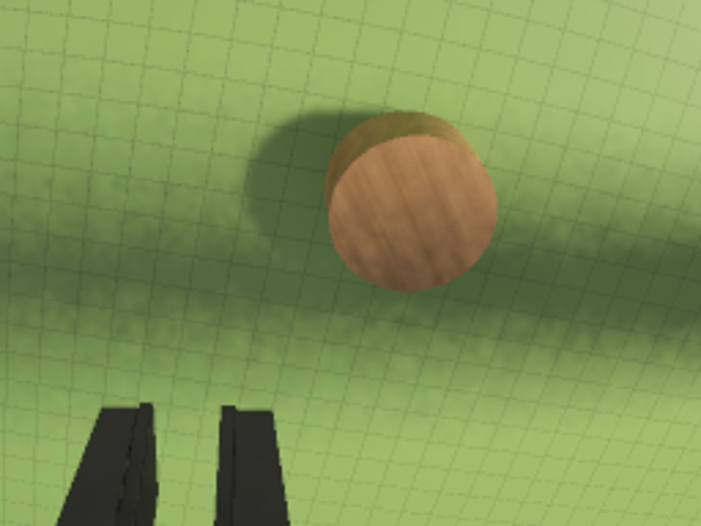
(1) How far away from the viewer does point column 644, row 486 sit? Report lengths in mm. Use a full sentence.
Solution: The camera is separated from point column 644, row 486 by 328 millimetres.
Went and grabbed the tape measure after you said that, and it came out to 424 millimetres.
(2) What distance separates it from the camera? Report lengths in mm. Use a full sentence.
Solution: Along the camera's viewing axis, point column 644, row 486 is 424 millimetres out.
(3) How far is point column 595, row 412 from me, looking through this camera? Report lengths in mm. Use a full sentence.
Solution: The depth at point column 595, row 412 is 399 millimetres.
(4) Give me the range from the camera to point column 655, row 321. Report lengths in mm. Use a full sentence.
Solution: Seen from the camera, point column 655, row 321 lies at a depth of 378 millimetres.
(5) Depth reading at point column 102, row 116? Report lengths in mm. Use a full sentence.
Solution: Point column 102, row 116 is at a depth of 315 millimetres.
